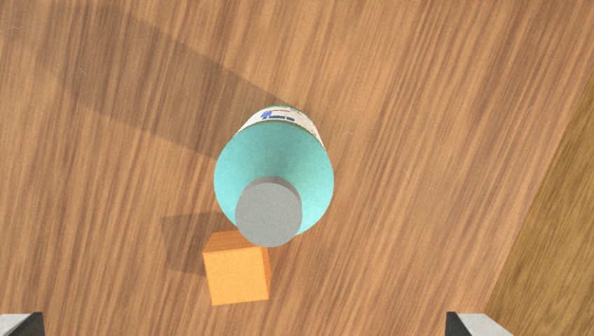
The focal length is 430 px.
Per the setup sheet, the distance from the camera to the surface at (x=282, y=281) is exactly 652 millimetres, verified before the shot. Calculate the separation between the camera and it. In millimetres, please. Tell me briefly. According to the information above, 652 millimetres.
